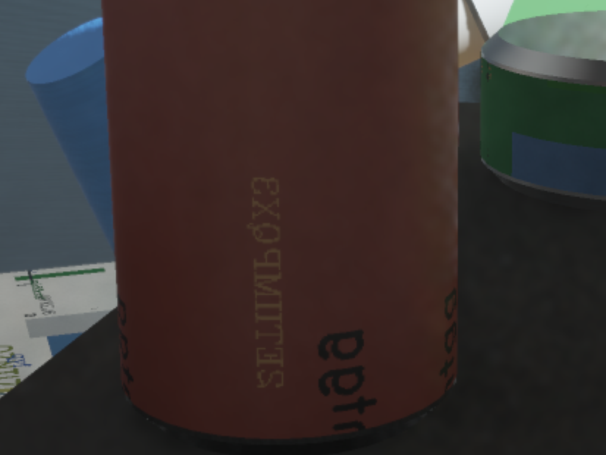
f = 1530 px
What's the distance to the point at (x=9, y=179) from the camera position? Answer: 269.1 centimetres
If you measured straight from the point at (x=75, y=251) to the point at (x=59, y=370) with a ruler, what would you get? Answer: 248.1 centimetres
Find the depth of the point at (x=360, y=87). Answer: 20.9 centimetres
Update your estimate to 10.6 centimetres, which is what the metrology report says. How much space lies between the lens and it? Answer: 10.6 centimetres
